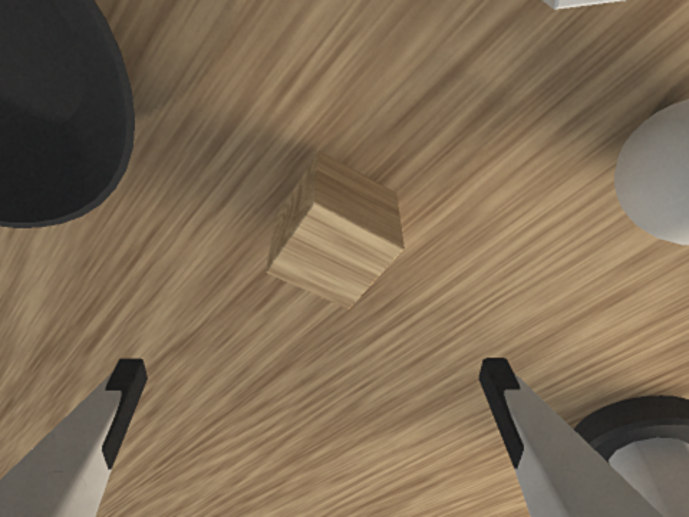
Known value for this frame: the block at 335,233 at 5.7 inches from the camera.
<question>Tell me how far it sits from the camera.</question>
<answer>5.7 inches</answer>
